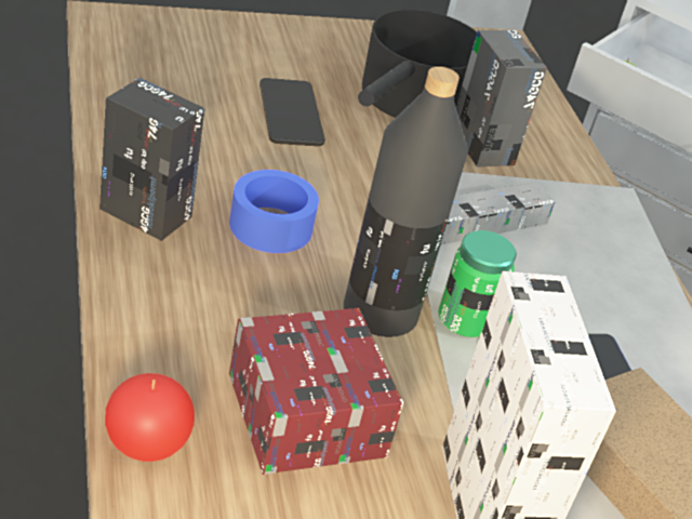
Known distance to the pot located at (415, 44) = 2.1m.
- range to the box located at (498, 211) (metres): 1.734
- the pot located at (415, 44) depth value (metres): 2.1
